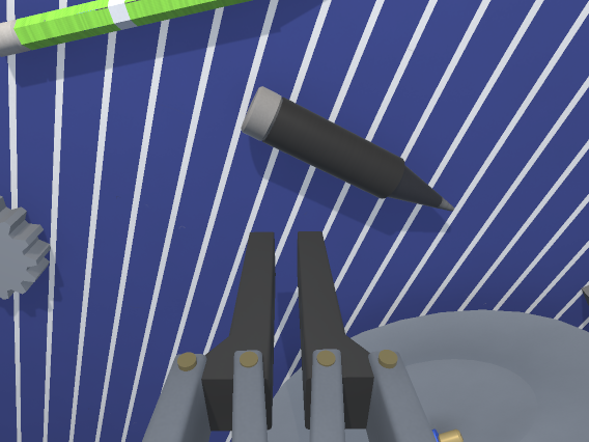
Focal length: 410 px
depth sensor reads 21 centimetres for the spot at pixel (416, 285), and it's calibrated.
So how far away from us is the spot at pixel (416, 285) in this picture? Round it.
21 centimetres
